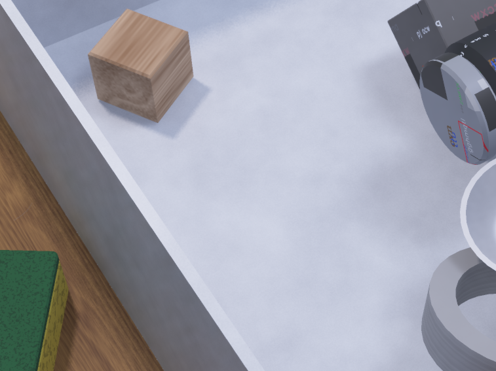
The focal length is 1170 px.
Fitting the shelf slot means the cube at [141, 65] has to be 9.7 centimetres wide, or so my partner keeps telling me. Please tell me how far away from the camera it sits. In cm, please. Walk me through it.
Physical size ~ 6.6 cm
Edges: (94, 46), (187, 83)
Size in the image = sqrt((187 - 94)**2 + (83 - 46)**2) = 100 px
Depth = focal length * physical size / size in the image = 1170 * 6.6 / 100 = 77.2 cm
